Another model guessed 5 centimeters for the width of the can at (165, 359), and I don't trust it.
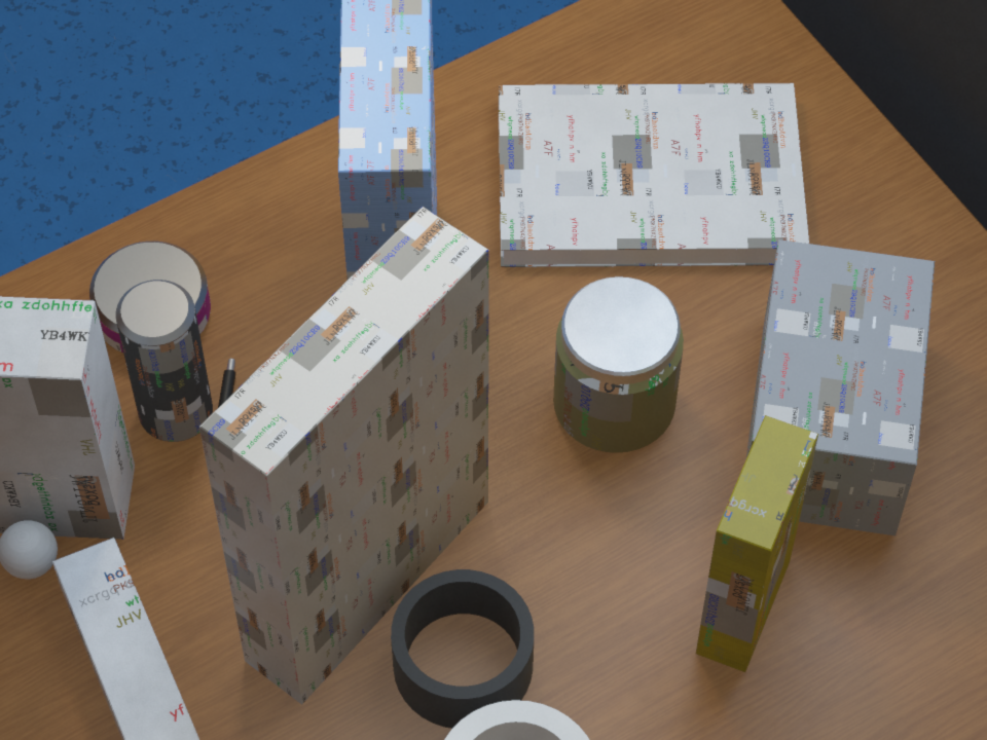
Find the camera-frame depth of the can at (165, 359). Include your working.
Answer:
Real span ≈ 5.2 cm
Opposite edges: (128, 369), (203, 352)
Apparent span = √((203 - 128)² + (369 - 352)²) = 77 px
Focal length ≈ 2420 px
Distance = focal length × real span / apparent span = 2420 × 5.2 / 77 = 163.4 cm
